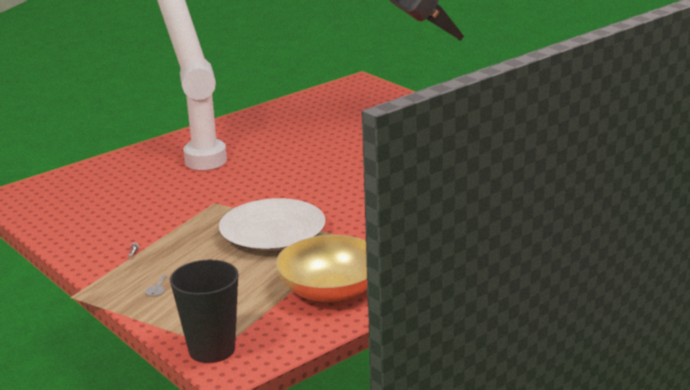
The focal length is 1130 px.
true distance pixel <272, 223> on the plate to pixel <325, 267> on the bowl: 0.18 m
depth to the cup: 1.42 m
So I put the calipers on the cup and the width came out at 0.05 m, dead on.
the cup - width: 0.05 m
